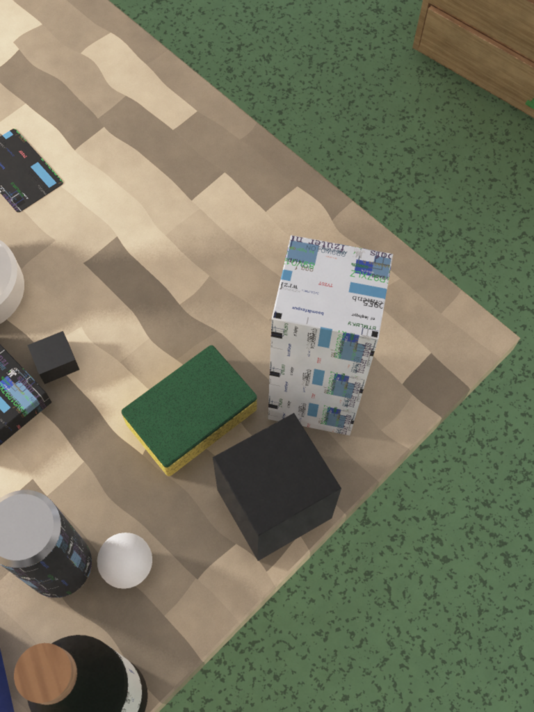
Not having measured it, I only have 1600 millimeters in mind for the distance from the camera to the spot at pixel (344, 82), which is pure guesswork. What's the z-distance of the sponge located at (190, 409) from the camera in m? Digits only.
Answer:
0.747
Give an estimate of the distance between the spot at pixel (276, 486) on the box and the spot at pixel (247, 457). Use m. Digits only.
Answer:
0.031
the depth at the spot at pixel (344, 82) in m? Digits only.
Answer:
2.029
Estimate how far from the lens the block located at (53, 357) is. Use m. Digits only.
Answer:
0.775
